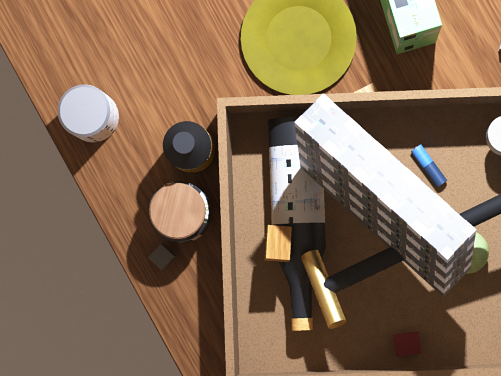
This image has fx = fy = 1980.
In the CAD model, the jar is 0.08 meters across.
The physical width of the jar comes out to 0.08 meters.
